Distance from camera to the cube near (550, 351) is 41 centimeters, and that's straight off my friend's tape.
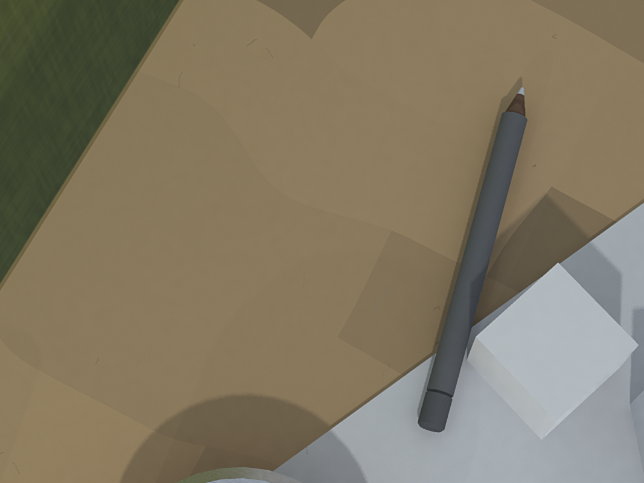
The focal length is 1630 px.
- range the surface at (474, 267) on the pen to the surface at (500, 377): 3 centimeters.
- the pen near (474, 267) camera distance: 44 centimeters.
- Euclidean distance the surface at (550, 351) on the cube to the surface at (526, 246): 5 centimeters.
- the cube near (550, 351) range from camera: 41 centimeters.
